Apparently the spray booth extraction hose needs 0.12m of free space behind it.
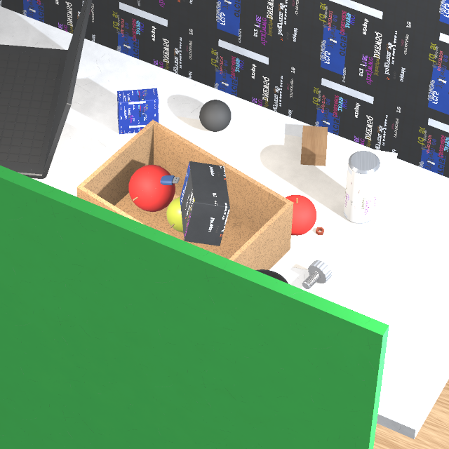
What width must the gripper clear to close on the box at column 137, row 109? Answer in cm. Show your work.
Distance from the camera ≈ 385.9 cm
Edges: (118, 112), (158, 110)
Apparent span = sqrt((158 - 118)^2 + (112 - 110)^2) = 40 px
Focal length ≈ 2200 px
True span = distance from the camera * apparent span / focal length = 385.9 * 40 / 2200 = 7.0 cm
